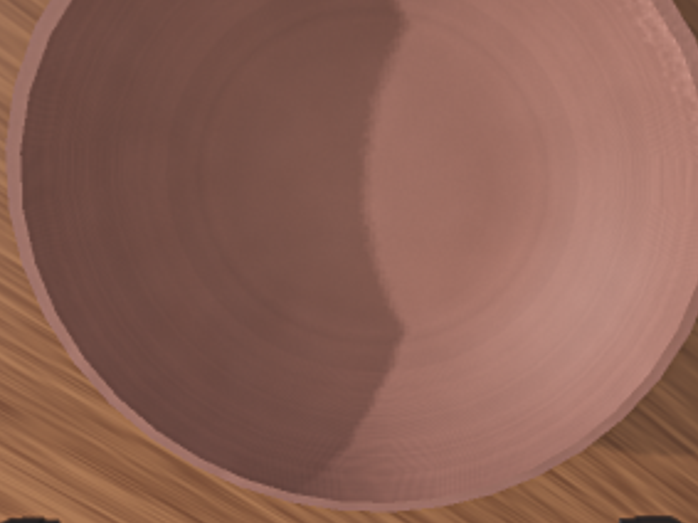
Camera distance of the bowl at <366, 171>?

196 mm

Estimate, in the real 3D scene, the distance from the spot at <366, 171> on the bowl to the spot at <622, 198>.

62 mm

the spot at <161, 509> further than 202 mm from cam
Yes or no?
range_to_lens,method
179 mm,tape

No

